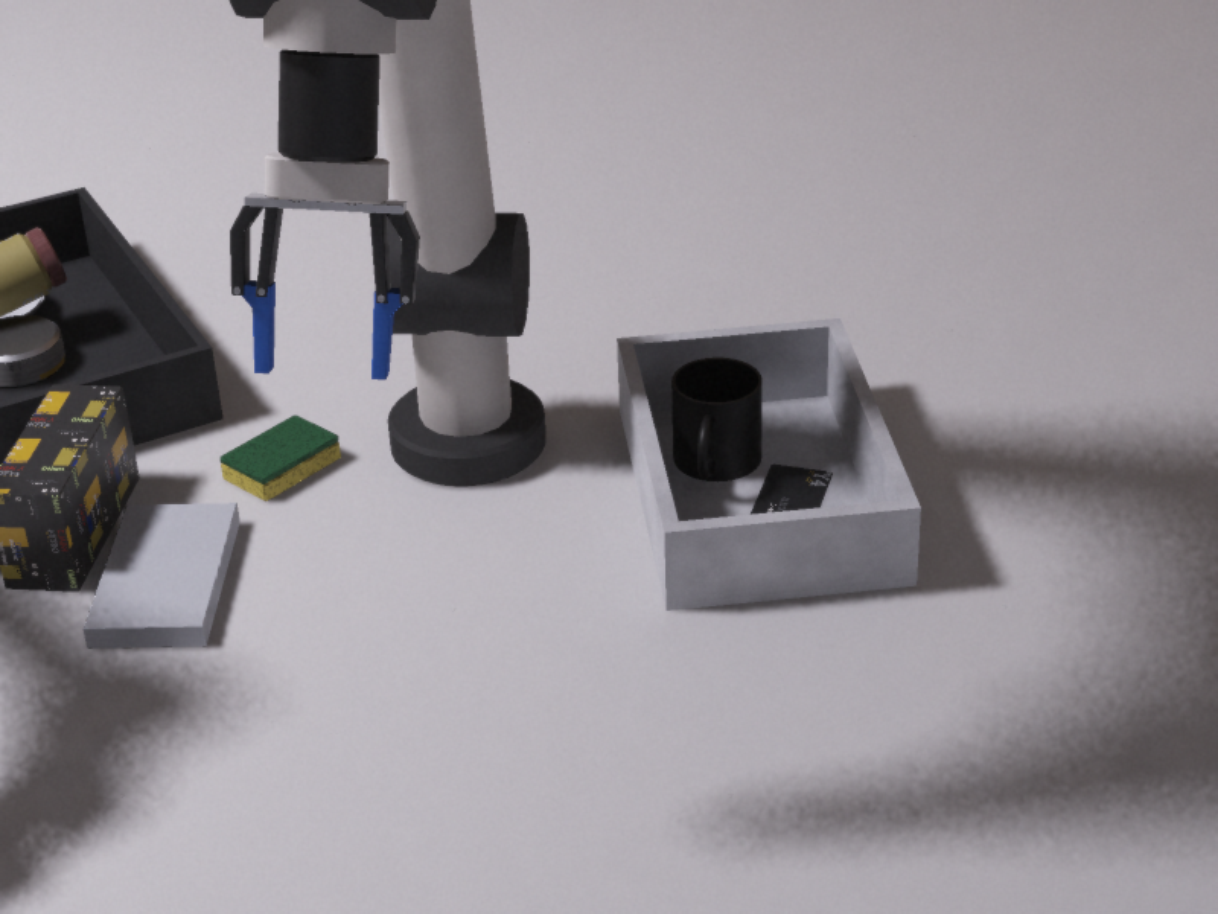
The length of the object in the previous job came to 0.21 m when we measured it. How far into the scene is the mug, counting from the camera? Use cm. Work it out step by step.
True size: about 10.8 cm
Opposite edges: (717, 358), (717, 480)
Size in the image = 480 - 358 = 122 px
Focal length: about 2150 px
Depth = focal length * true size / size in the image = 2150 * 10.8 / 122 = 190.3 cm
